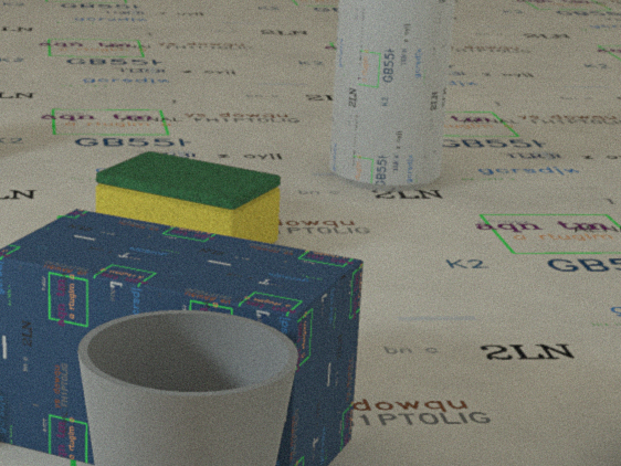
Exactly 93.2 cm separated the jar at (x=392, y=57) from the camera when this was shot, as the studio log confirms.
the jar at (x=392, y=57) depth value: 93.2 cm
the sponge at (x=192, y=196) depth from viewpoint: 81.2 cm
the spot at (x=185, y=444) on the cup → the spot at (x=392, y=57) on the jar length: 48.5 cm
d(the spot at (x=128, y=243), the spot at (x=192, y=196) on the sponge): 20.5 cm
